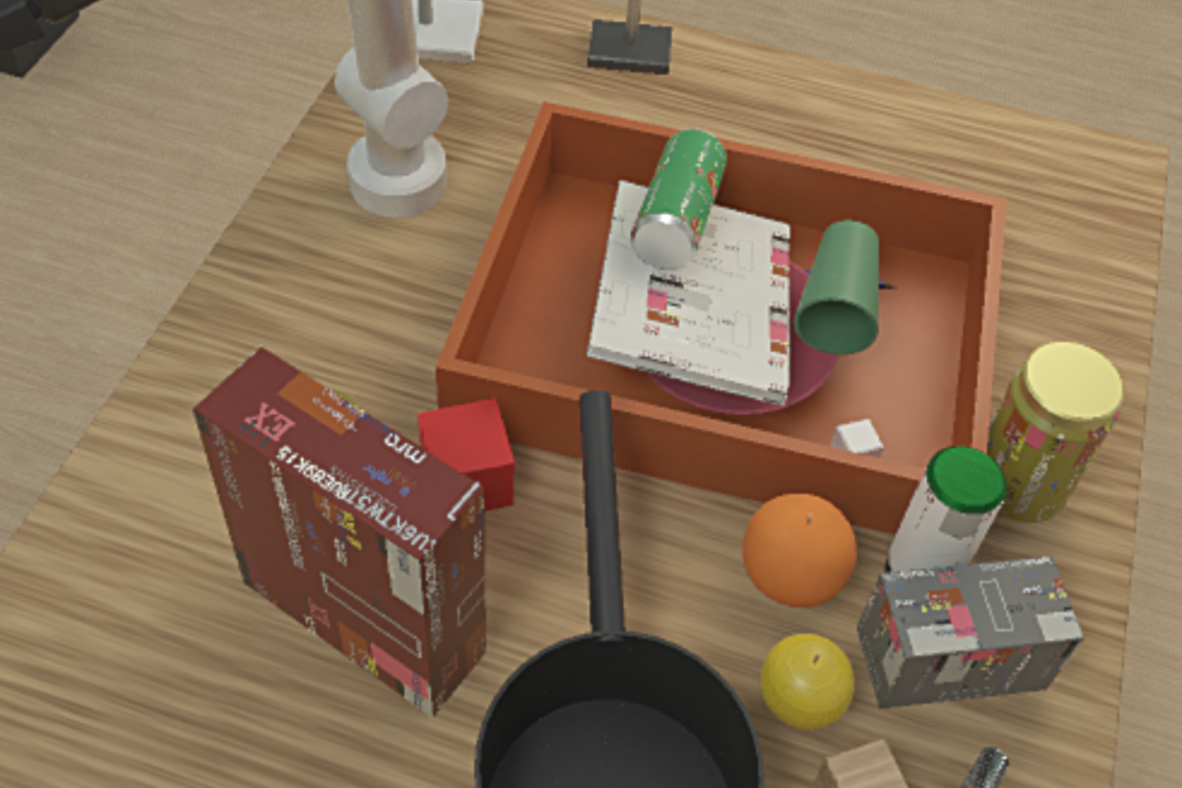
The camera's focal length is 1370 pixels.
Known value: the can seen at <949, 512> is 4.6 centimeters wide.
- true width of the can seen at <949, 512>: 4.6 centimeters
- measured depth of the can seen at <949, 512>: 81.3 centimeters
